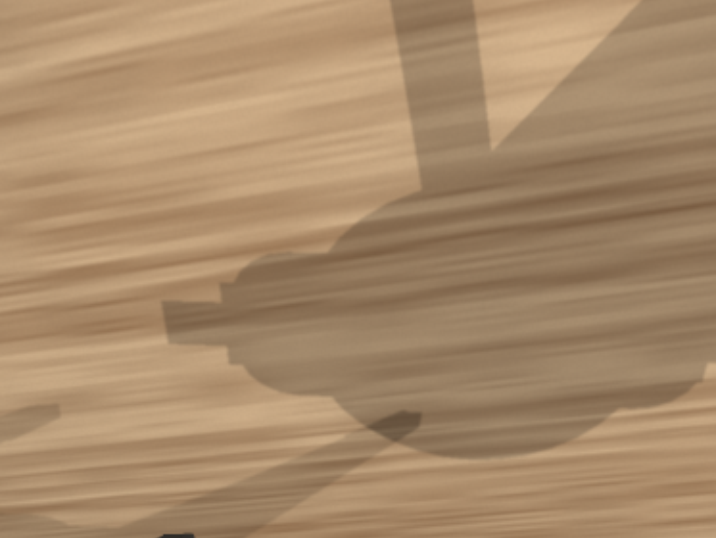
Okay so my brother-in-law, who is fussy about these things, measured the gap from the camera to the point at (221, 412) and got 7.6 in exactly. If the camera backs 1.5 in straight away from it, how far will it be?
Going by the figure you gave, it's 9.1 in.
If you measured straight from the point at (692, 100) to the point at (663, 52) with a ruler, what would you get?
I get 0.5 in.
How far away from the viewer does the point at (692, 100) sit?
That's 5.4 in.
